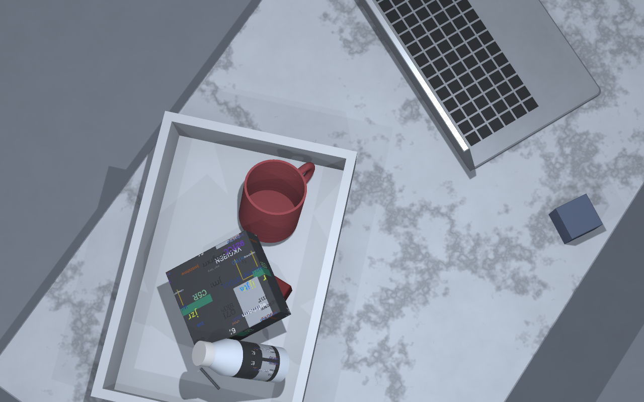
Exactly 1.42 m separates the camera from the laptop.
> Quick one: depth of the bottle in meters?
1.23 m
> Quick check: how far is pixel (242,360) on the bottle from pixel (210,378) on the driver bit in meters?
0.14 m
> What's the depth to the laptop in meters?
1.42 m
